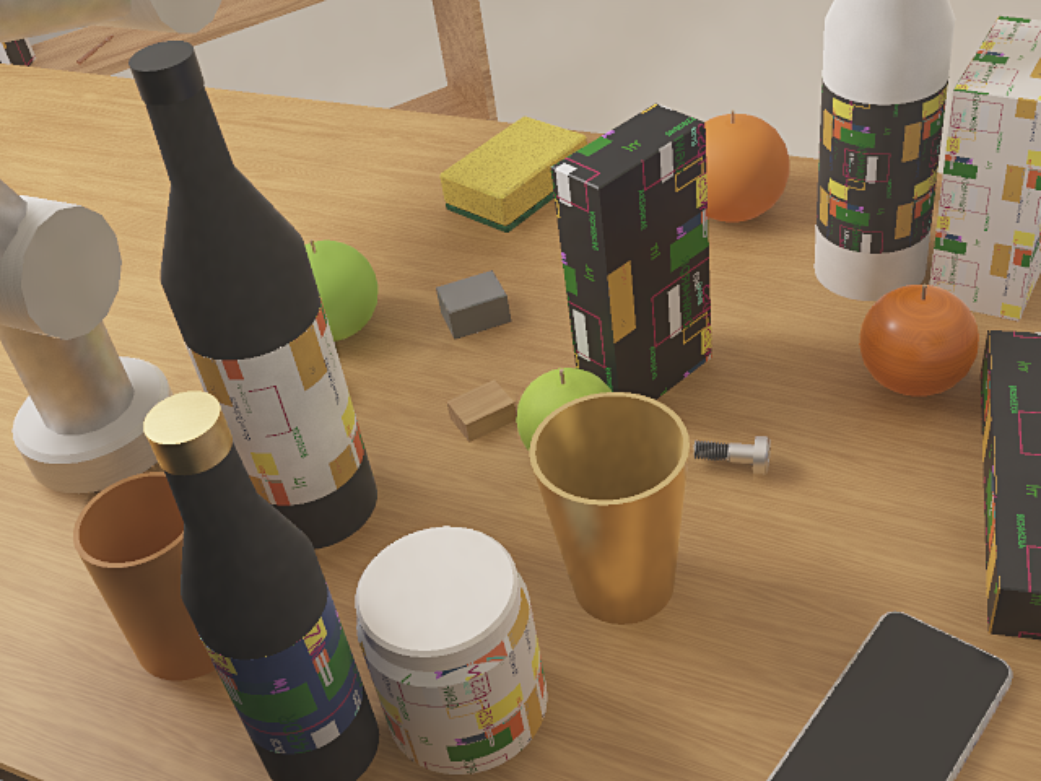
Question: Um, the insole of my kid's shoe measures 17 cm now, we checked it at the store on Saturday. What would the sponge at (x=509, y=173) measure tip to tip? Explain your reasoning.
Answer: Distance from the camera ≈ 97.2 cm
Opposite edges: (457, 214), (576, 132)
Span in pixels = √((576 - 457)² + (214 - 132)²) = 145 px
Focal length ≈ 1210 px
Physical span = distance from the camera × span in pixels / focal length = 97.2 × 145 / 1210 = 11.6 cm
